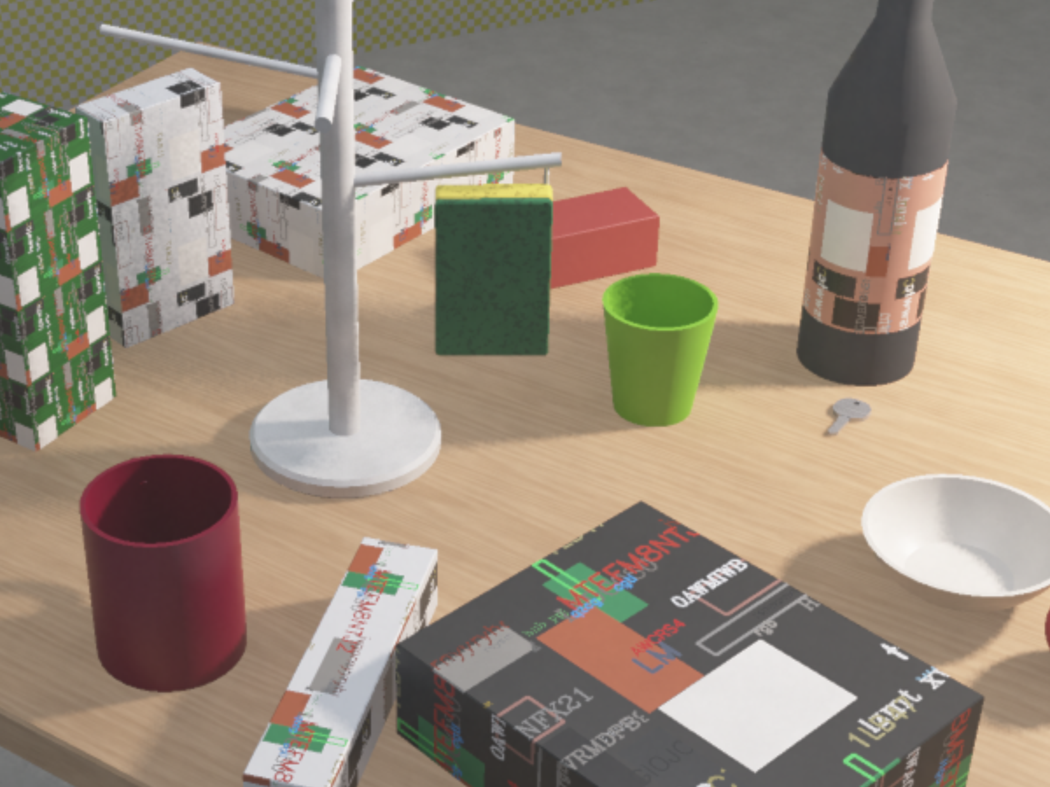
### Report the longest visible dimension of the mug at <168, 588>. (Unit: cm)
Probably 12.8 centimeters.

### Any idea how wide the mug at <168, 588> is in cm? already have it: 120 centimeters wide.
It looks closer to 8.1 centimeters, so I'd double-check that 120 centimeters.

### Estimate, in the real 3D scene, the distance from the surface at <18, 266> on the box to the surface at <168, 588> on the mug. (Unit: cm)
Somewhere around 26.3 centimeters.

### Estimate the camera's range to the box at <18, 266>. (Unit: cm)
Depth: 116.1 centimeters.

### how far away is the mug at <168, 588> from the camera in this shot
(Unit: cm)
I'd say 99.6 centimeters.

